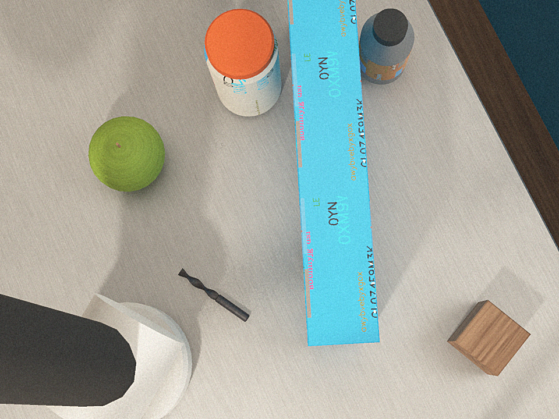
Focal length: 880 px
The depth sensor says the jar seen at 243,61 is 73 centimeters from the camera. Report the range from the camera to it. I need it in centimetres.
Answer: 73 centimeters.
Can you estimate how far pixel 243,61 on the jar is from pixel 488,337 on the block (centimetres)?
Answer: 32 centimeters.
